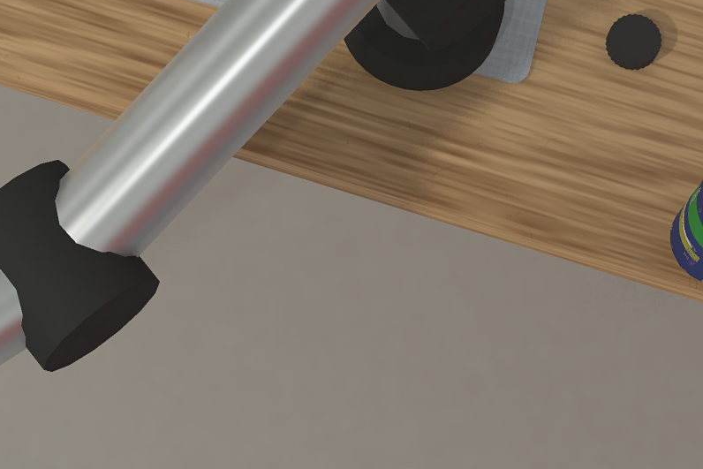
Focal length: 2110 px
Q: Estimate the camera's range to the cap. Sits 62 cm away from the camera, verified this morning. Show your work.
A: Distance from the camera ≈ 62.0 cm (from the question)
Answer: 62.0 cm
